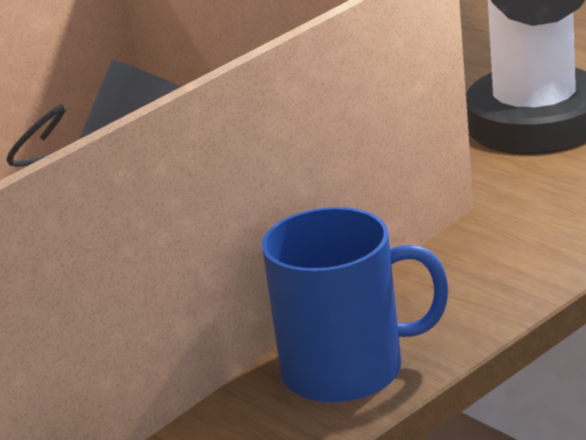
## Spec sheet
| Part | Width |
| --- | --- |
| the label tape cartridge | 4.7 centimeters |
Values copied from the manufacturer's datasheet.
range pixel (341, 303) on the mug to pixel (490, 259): 21.6 centimeters
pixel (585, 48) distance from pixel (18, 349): 79 centimeters
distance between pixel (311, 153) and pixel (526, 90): 31.4 centimeters
